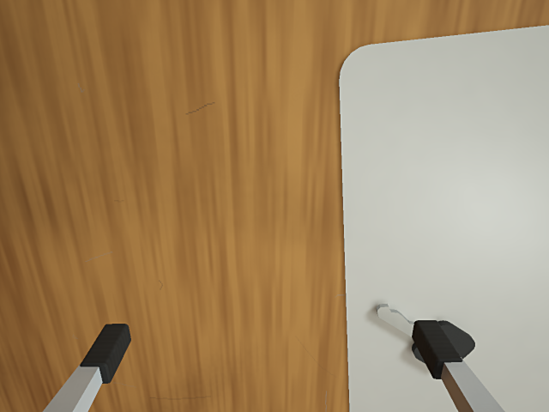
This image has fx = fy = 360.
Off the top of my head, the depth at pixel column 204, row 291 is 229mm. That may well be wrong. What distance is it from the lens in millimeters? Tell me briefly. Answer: Depth: 171mm.
